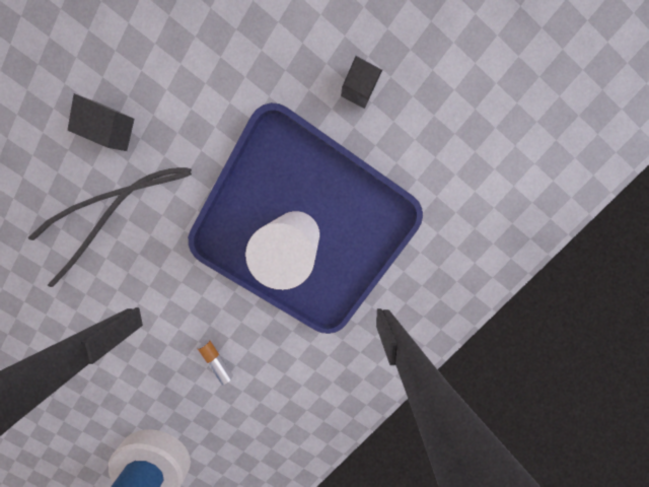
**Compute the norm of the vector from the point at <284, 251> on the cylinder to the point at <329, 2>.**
Around 20.6 centimetres, point to point.

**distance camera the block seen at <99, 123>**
Depth: 20 centimetres.

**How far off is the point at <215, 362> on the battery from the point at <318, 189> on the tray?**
I'd say 21.4 centimetres.

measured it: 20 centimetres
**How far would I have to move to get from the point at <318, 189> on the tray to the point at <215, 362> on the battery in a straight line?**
According to the information above, 20 centimetres.

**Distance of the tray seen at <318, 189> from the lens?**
Depth: 21.1 centimetres.

